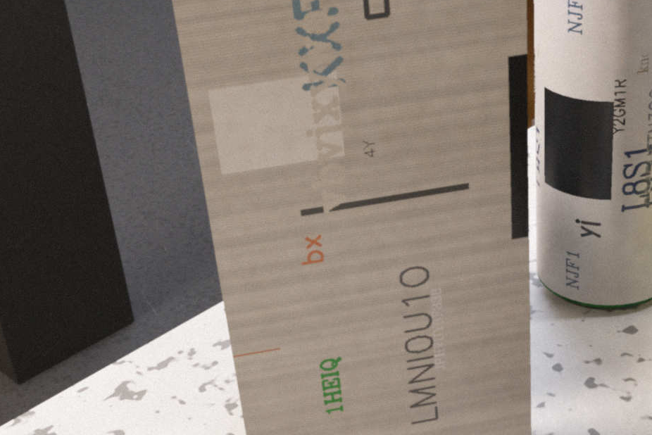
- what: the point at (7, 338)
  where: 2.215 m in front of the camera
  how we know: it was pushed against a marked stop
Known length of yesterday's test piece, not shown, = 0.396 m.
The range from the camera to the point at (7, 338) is 2.215 m.
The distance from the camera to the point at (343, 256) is 0.343 m.
